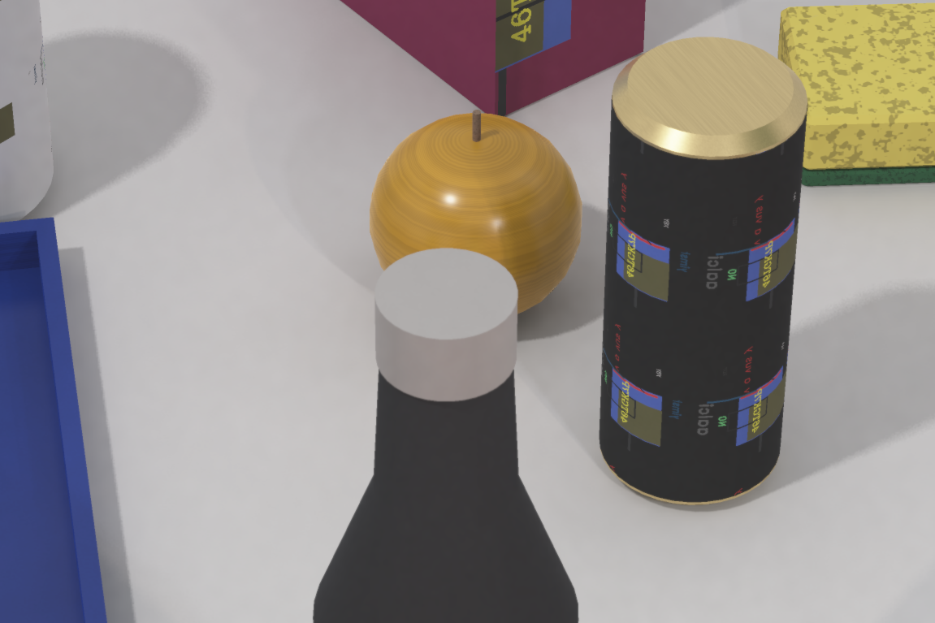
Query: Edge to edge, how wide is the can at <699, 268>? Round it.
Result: 0.05 metres
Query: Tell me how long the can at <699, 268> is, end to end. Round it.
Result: 0.14 metres
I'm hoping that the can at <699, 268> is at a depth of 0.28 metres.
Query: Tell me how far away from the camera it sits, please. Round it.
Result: 0.99 metres
